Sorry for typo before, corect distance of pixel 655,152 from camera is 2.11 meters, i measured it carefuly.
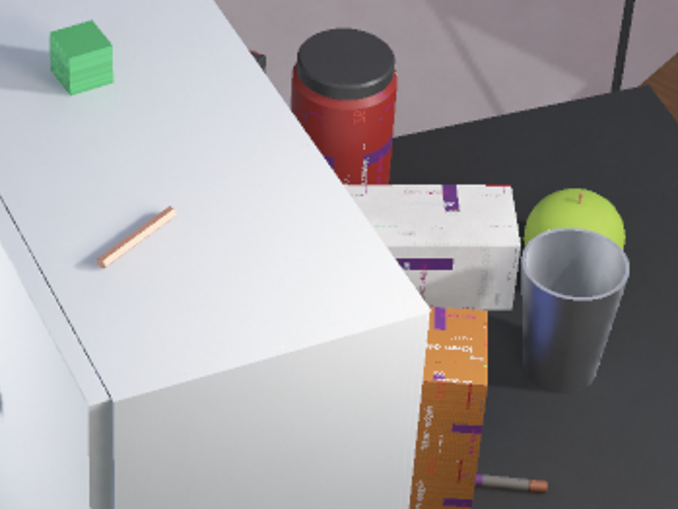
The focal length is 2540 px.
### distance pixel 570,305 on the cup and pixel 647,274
0.19 meters

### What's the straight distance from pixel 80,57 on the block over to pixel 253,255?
0.19 meters

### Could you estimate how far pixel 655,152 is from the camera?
2.11 meters

